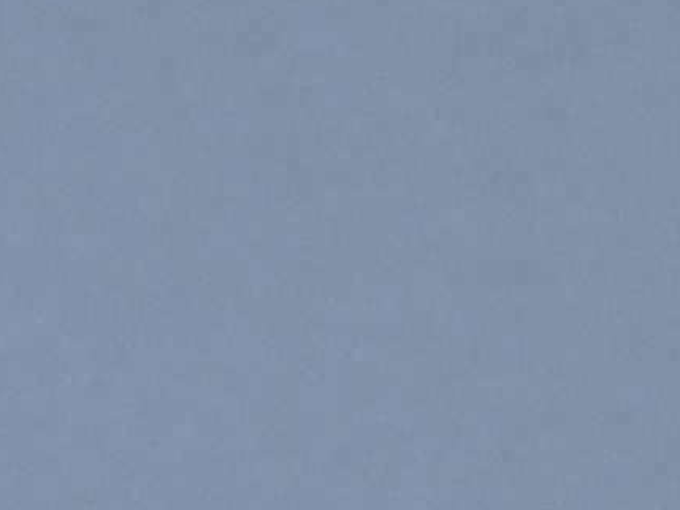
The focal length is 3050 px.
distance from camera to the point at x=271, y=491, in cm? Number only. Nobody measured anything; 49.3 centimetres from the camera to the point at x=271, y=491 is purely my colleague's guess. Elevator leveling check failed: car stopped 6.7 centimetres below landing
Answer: 34.4
